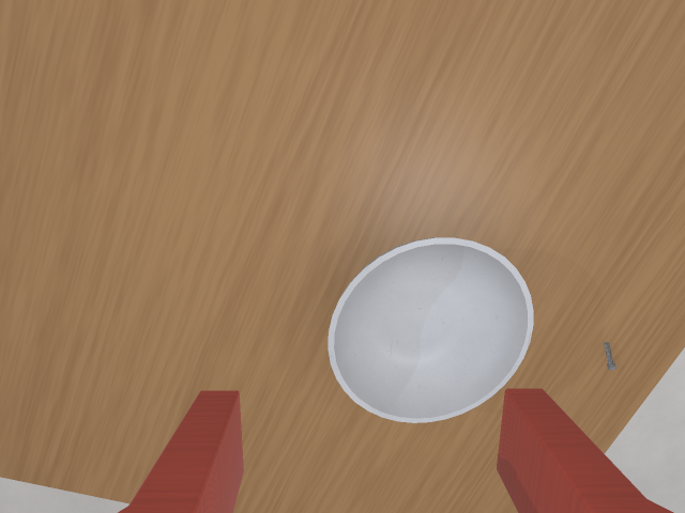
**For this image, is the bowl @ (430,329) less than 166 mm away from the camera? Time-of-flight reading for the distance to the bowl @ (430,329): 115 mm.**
Yep

